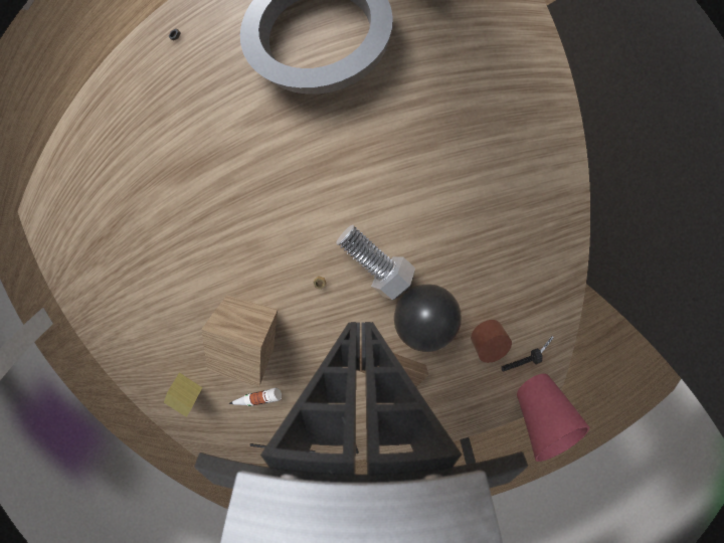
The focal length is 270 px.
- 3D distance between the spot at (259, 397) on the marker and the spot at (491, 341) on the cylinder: 10.8 inches
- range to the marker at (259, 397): 11.5 inches
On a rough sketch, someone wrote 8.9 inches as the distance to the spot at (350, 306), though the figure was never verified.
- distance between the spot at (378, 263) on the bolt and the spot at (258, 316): 4.7 inches
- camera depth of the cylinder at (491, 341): 9.2 inches
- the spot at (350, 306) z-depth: 9.6 inches
